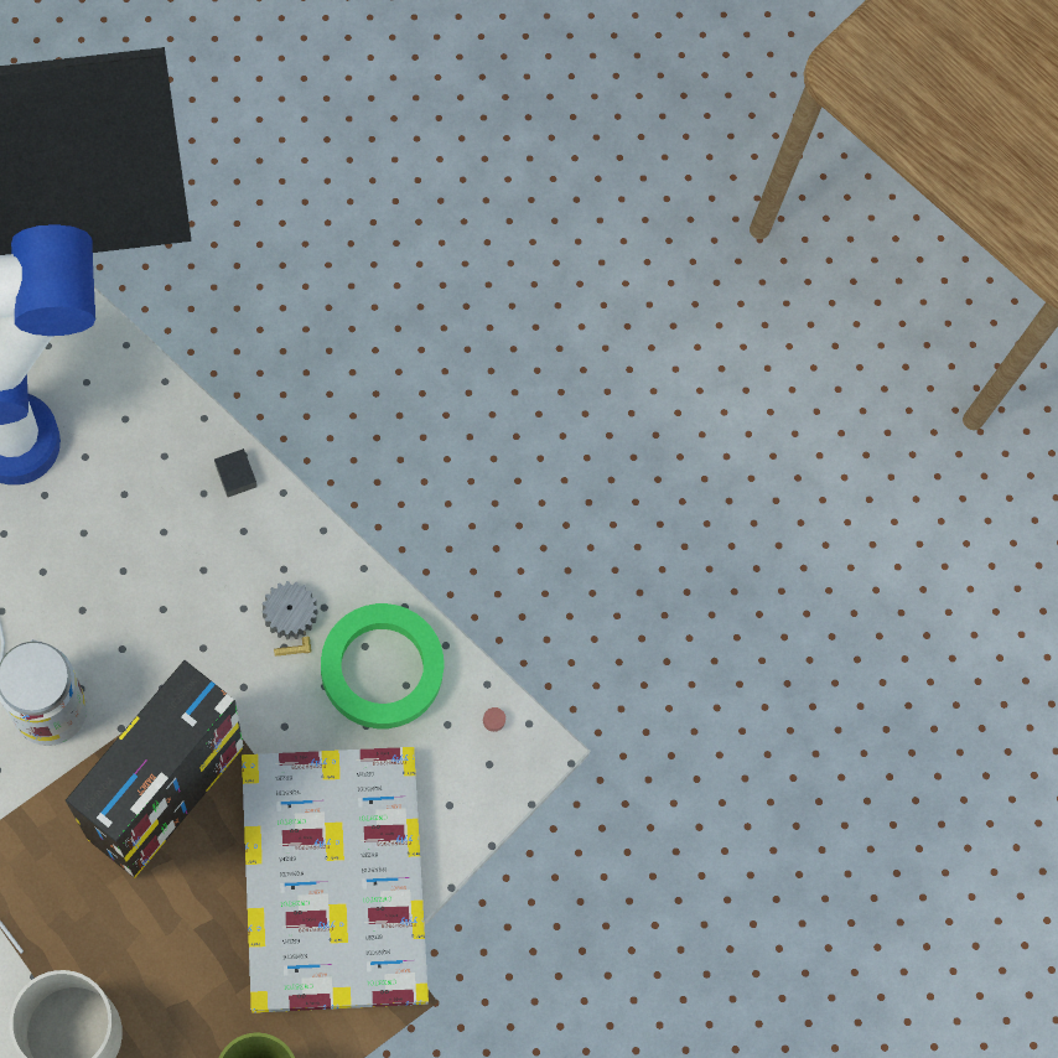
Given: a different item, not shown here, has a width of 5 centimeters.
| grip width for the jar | 7 centimeters |
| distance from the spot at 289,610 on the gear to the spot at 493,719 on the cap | 22 centimeters |
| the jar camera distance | 220 centimeters |
